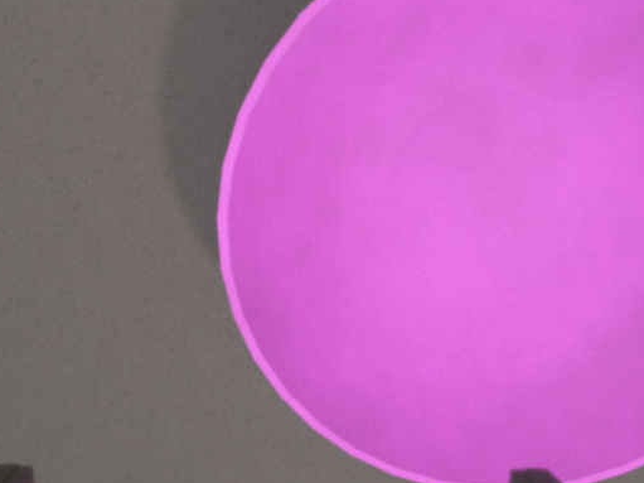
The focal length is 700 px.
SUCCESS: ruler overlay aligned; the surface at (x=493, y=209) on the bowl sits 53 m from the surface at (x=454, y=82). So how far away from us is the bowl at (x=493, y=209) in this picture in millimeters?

279 millimeters

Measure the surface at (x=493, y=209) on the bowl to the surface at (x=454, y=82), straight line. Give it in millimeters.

53 m can't be right. It looks like about 53 millimeters.

